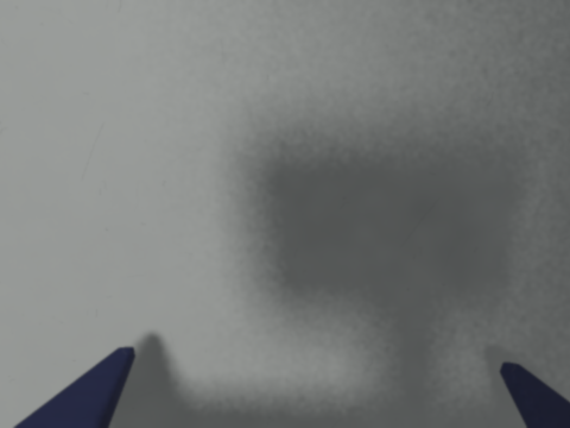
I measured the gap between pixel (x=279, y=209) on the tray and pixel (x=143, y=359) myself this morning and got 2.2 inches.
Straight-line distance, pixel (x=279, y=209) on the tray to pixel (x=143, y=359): 2.2 inches.
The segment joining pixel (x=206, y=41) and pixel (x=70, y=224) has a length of 2 inches.
